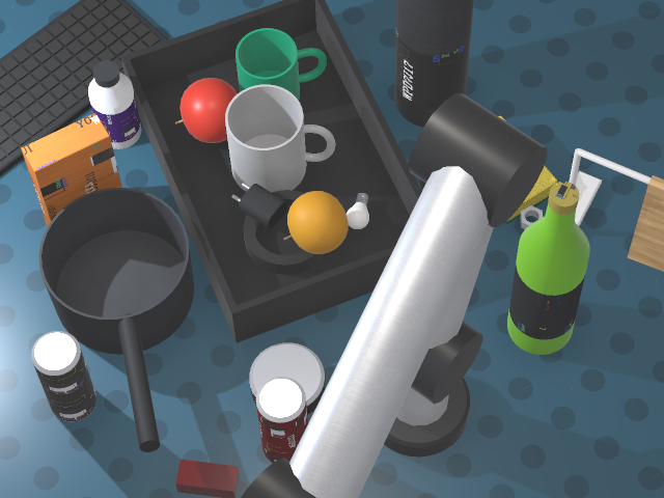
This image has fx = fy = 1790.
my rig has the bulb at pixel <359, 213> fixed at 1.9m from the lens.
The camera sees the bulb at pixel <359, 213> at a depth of 1.9m.
